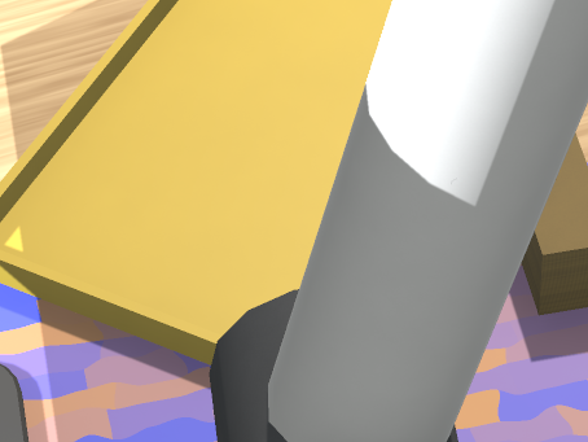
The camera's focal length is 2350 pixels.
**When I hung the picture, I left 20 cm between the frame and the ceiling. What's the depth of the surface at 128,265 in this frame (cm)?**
115.3cm

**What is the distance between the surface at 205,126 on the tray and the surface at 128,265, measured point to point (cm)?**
9.9cm

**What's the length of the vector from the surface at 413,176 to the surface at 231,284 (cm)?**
37.4cm

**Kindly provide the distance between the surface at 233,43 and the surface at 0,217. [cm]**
16.7cm

